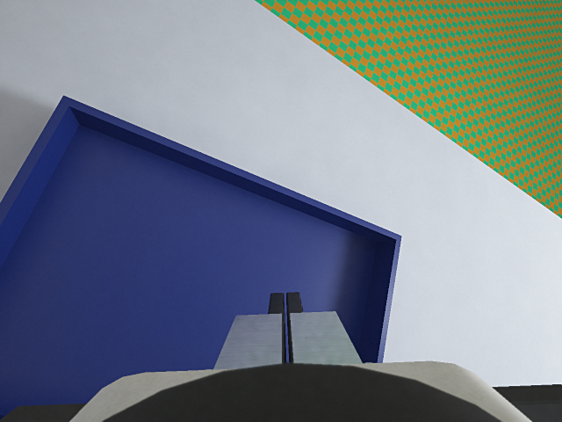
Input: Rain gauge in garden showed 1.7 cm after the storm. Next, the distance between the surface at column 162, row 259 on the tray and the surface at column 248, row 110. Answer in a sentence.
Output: The surface at column 162, row 259 on the tray and the surface at column 248, row 110 are 16.3 cm apart.
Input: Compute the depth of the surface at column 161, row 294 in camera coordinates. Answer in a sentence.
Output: Measured from the camera, the surface at column 161, row 294 is 23 cm away.
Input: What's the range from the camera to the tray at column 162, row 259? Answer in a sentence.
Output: The tray at column 162, row 259 has a depth from the camera of 23.5 cm.
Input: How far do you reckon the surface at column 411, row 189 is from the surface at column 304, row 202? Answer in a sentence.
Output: From the surface at column 411, row 189 to the surface at column 304, row 202 it is 16.7 cm.
